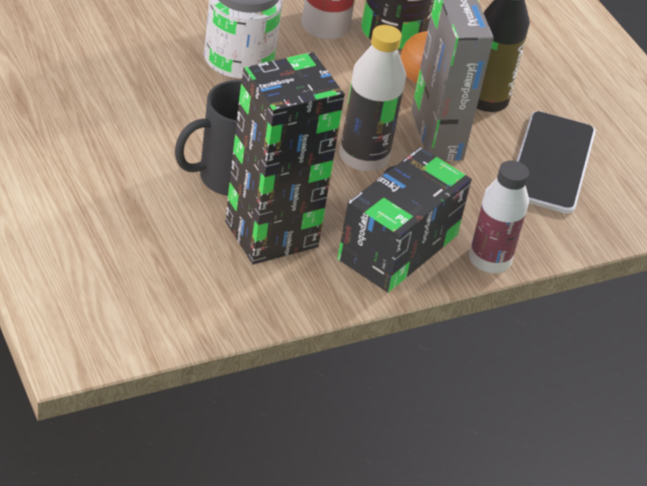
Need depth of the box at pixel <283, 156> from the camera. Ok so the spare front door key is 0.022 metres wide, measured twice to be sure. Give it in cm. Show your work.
Actual size: about 10.1 cm
Opposite edges: (234, 152), (332, 164)
Size in the image = sqrt((332 - 234)^2 + (164 - 152)^2) = 99 px
Focal length: about 1690 px
Distance from the camera = focal length * actual size / size in the image = 1690 * 10.1 / 99 = 172.4 cm
